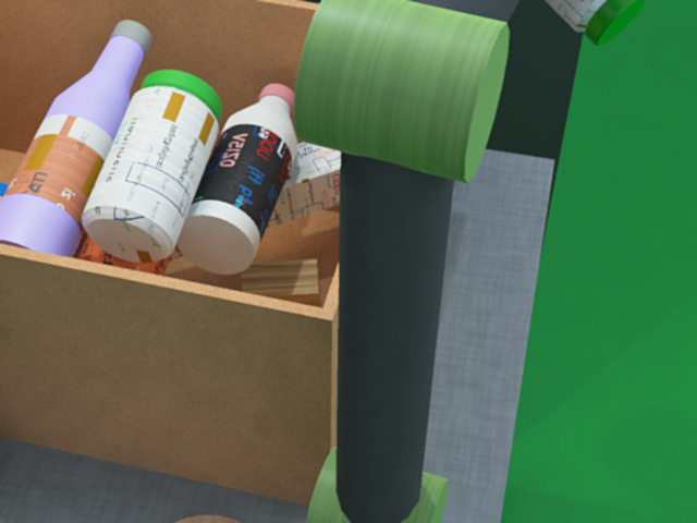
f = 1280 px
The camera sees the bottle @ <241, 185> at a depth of 36.2in.
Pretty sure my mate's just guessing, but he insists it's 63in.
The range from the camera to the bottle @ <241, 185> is 36.2in.
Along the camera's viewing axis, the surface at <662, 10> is 104.1in out.
